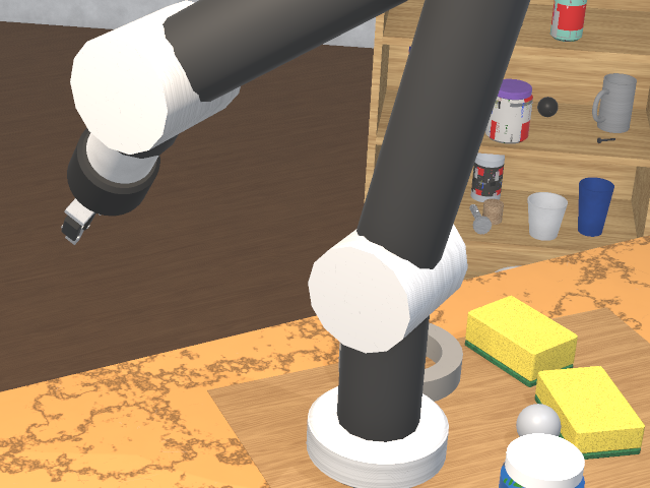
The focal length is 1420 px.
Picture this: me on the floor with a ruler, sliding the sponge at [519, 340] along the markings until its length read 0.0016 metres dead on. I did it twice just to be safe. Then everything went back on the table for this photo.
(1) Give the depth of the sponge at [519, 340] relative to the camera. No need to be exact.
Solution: 1.3 metres
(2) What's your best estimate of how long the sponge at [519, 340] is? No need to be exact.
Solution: I think there's been a mix-up: it looks like 0.1 metres, not 0.0016 metres.
